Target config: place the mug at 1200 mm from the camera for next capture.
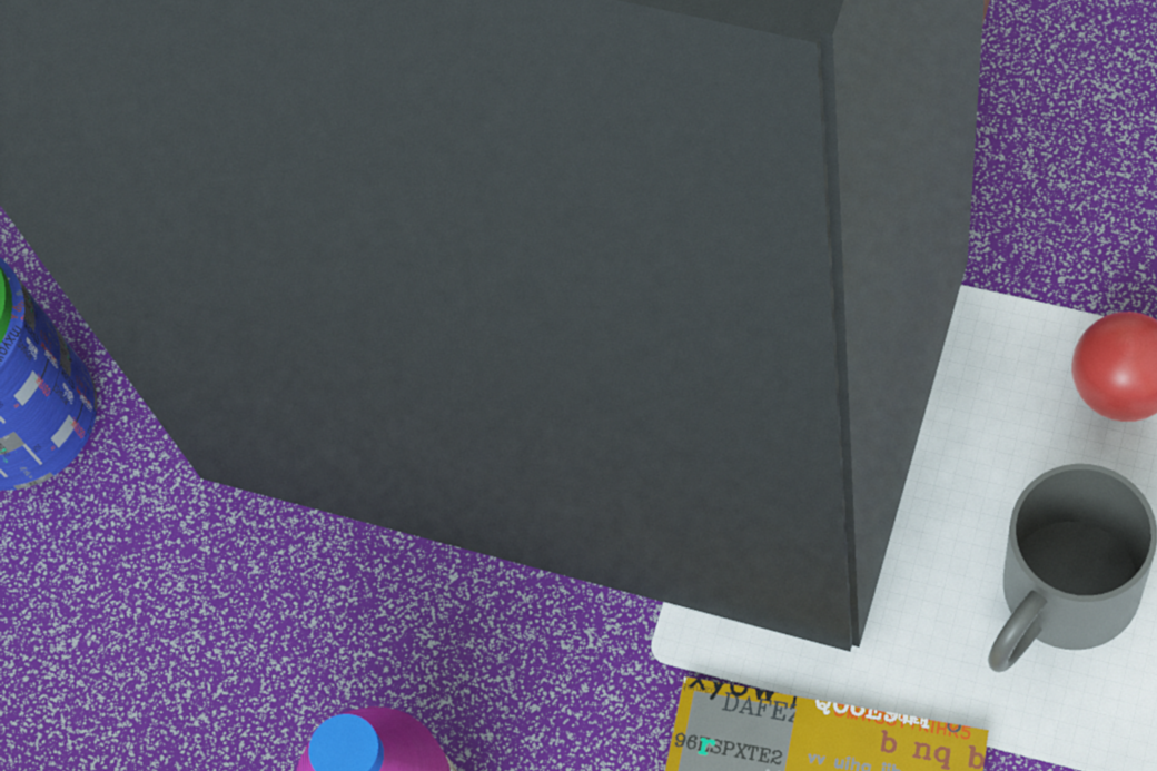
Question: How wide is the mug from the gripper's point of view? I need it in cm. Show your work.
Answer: Distance from the camera ≈ 114.5 cm
Edges: (1004, 561), (1145, 584)
Size in the image = sqrt((1145 - 1004)^2 + (584 - 561)^2) = 143 px
Focal length ≈ 2400 px
True size = distance from the camera * size in the image / focal length = 114.5 * 143 / 2400 = 6.8 cm
